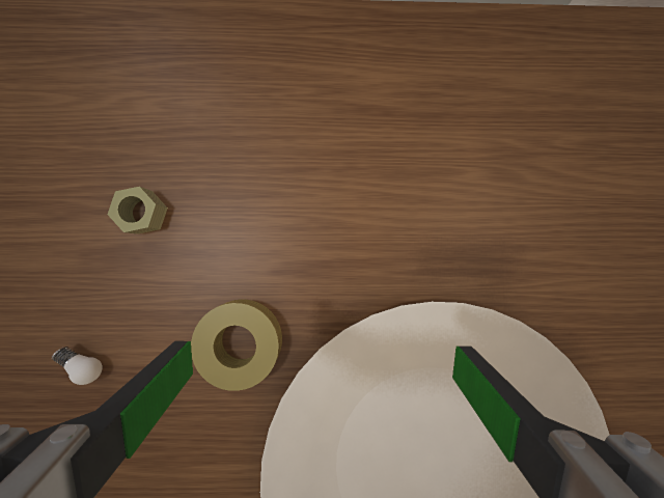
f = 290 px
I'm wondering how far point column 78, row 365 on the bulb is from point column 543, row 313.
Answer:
About 14.5 in, straight-line.
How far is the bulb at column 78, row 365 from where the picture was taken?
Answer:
About 8.6 in.
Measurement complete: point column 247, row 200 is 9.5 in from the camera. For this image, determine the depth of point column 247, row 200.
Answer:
That's 9.5 in.
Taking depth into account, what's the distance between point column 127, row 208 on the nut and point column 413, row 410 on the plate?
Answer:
11.1 in
